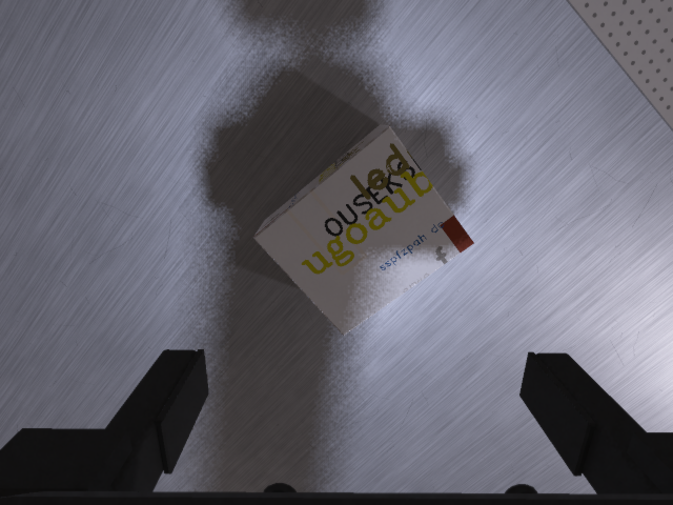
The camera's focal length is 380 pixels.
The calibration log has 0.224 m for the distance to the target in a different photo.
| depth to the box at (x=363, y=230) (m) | 0.193 |
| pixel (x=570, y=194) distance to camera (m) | 0.225 |
